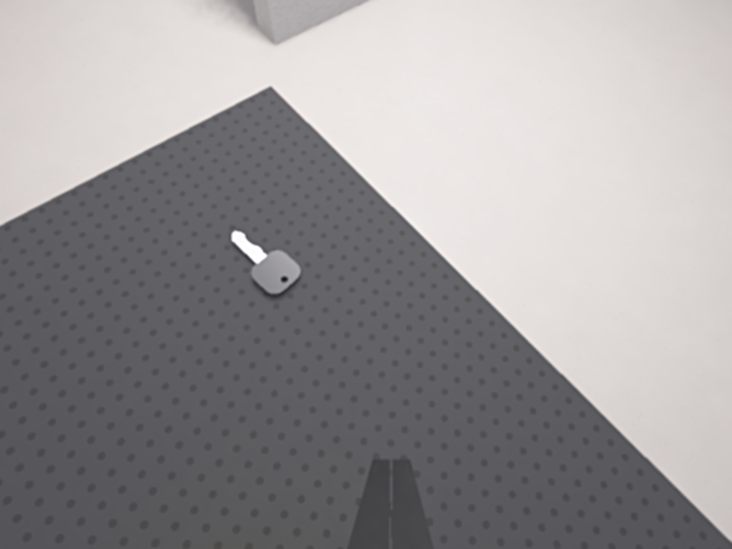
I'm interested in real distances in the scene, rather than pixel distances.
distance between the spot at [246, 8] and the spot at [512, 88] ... 80 centimeters.
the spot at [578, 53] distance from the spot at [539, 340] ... 93 centimeters.
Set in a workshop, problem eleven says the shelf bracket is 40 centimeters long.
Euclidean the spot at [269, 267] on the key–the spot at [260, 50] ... 124 centimeters.
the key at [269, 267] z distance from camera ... 26 centimeters.
